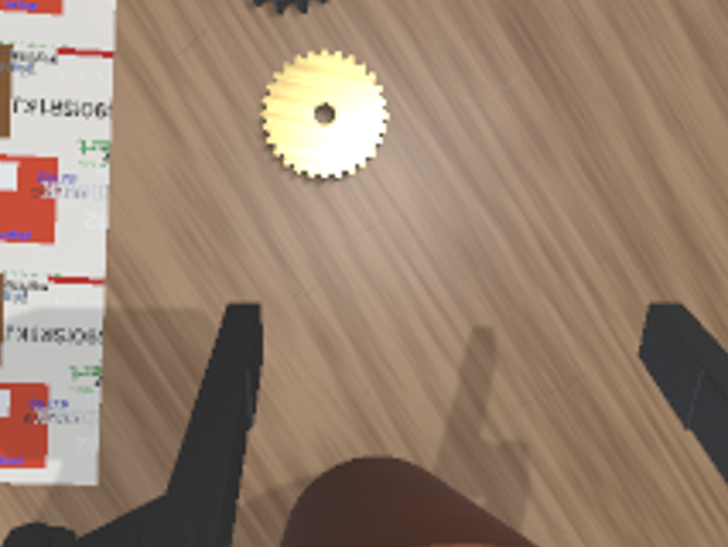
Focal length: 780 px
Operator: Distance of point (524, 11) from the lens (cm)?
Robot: Roughly 23.2 cm from the viewpoint.
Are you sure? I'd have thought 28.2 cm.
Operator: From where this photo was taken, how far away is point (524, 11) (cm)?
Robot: About 23.2 cm.
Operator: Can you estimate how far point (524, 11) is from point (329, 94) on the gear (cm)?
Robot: Roughly 6.4 cm.
